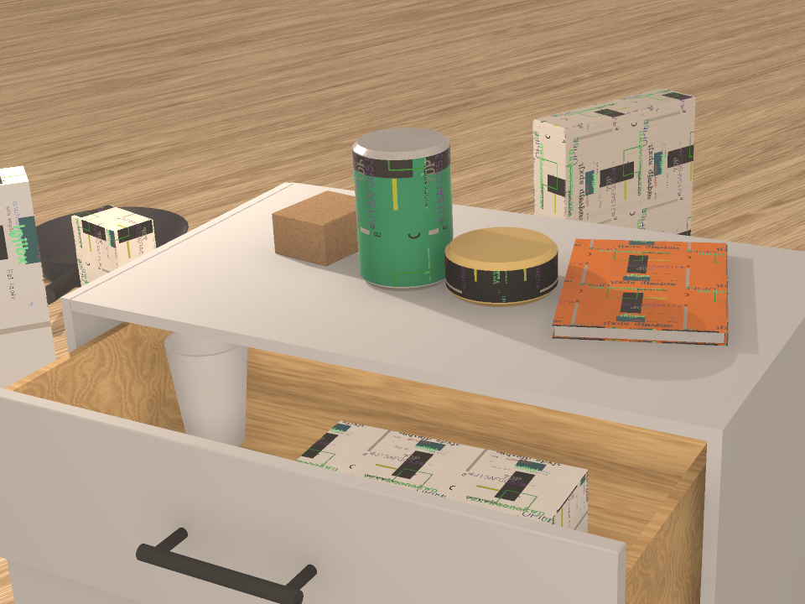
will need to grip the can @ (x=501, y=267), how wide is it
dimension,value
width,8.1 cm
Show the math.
True size = 8.1 cm (as stated)
Answer: 8.1 cm
